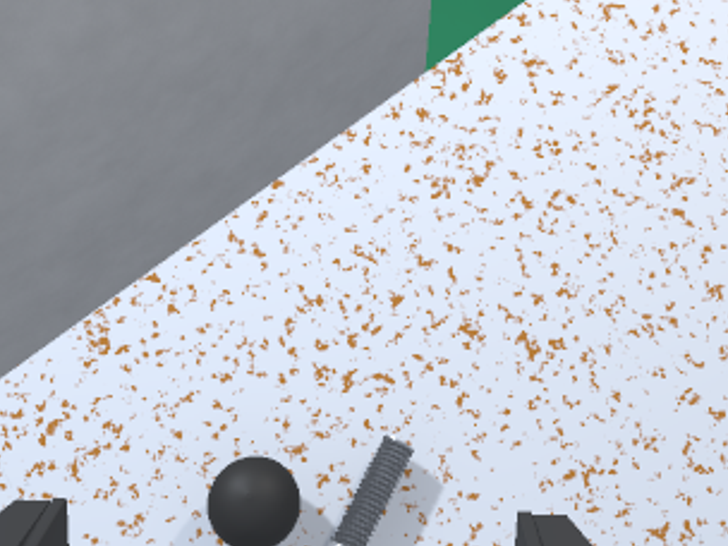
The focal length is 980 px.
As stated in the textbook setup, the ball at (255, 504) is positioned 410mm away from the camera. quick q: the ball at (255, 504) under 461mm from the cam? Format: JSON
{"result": true}
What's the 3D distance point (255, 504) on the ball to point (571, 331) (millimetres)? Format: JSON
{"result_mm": 175}
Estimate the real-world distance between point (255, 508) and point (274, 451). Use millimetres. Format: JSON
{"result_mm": 51}
